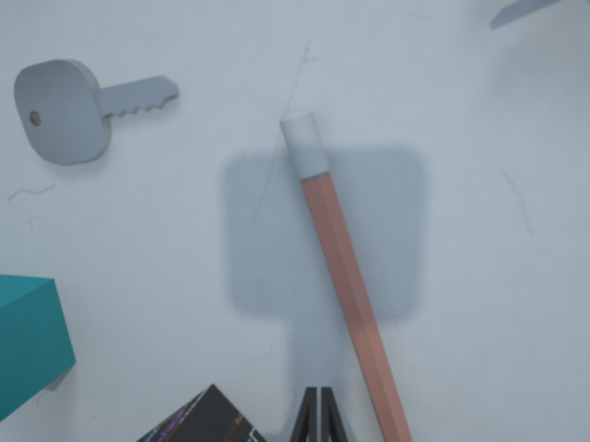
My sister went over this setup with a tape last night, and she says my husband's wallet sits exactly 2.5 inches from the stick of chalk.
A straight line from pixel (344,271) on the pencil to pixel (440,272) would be 0.8 inches long.
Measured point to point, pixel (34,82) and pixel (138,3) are 1.4 inches apart.
